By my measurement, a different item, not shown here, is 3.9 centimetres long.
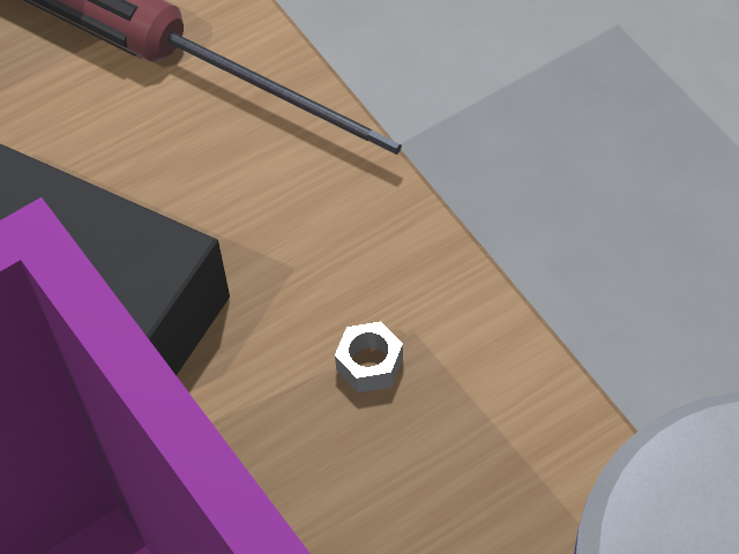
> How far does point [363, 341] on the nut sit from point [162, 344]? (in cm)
Approx. 5.5 cm.
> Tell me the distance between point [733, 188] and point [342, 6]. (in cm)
Approx. 40.5 cm.
